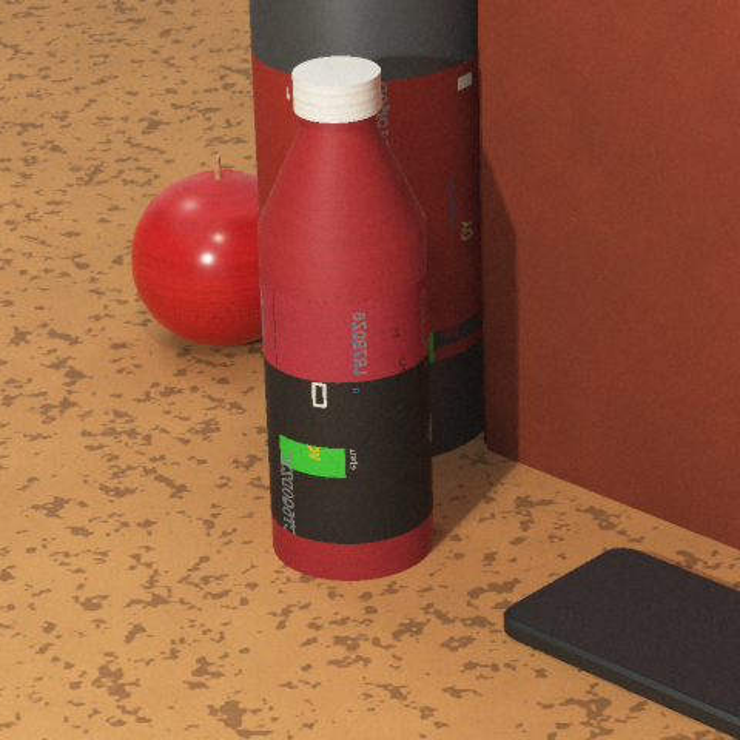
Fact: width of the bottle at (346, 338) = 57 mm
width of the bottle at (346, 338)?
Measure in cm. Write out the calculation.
True span = 5.7 cm, as given
Answer: 5.7 cm
